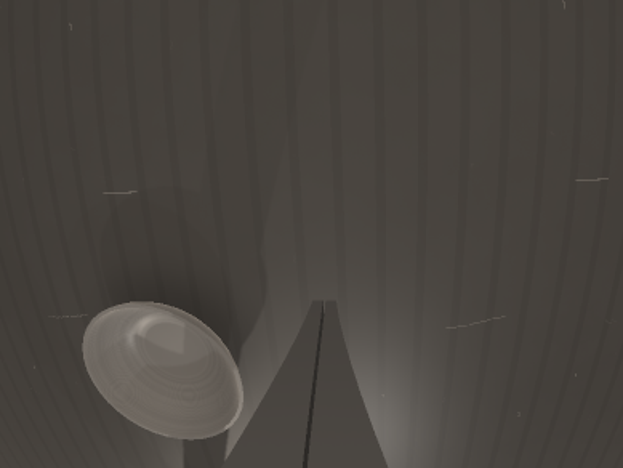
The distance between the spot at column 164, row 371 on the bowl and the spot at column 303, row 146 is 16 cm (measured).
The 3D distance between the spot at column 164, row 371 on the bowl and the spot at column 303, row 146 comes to 16 cm.
